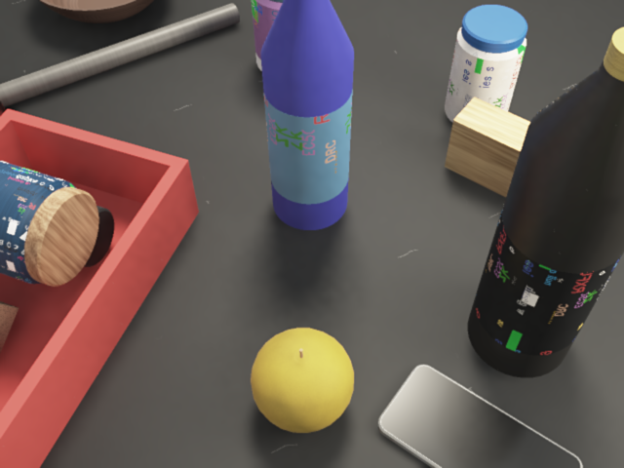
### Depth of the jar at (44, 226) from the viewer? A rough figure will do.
55 cm.

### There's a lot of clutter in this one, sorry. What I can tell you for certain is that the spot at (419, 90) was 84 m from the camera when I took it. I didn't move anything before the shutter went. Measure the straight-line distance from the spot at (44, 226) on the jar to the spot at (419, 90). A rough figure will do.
47 cm.

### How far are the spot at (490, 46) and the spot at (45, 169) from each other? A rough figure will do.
47 cm.

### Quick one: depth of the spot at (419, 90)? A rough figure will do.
I think there's been a mix-up: it looks like 84 cm, not 84 m.

